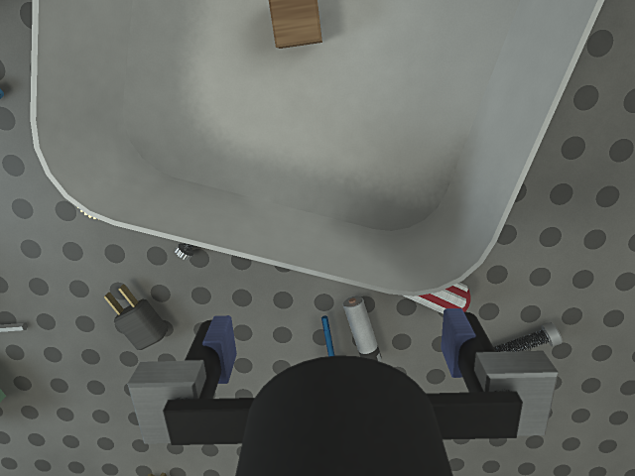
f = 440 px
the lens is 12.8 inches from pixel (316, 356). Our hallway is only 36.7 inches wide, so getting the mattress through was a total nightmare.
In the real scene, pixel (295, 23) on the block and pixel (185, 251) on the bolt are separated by 6.1 inches, point to point.
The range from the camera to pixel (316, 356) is 12.8 inches.
